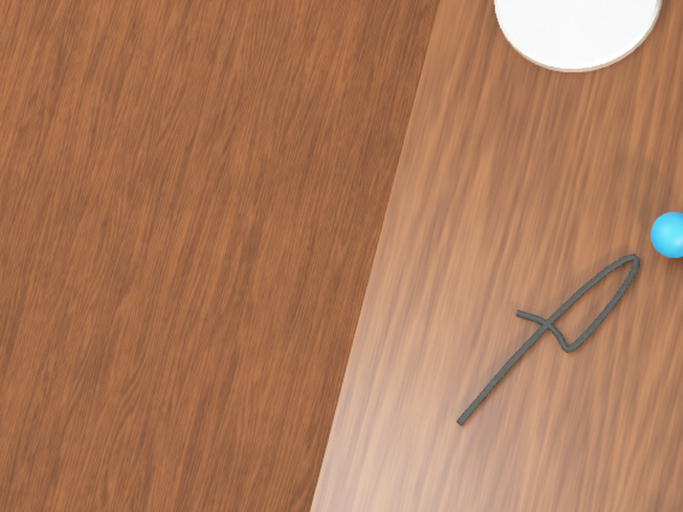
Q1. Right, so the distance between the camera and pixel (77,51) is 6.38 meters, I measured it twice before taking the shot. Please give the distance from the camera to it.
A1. 6.38 meters

